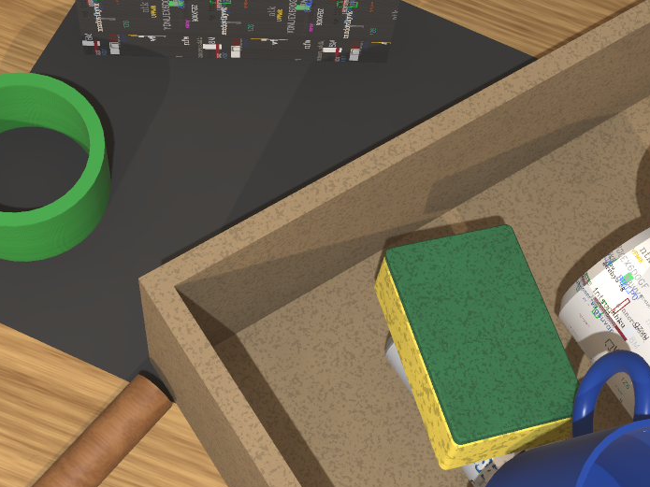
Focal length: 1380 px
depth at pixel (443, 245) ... 68 cm
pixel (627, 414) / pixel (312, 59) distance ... 28 cm
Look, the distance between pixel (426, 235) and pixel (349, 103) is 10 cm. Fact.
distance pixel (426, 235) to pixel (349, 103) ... 10 cm
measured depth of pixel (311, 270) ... 77 cm
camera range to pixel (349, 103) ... 86 cm
